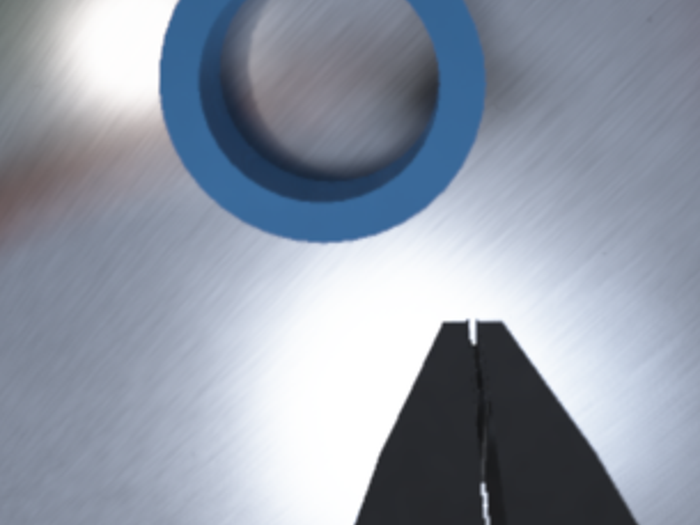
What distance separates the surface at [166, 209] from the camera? Roughly 0.271 m.
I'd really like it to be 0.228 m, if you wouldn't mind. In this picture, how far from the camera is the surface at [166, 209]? Roughly 0.271 m.
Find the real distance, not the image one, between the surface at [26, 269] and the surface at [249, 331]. Roughly 0.097 m.
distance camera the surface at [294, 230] Roughly 0.242 m.
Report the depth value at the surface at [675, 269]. Roughly 0.258 m.
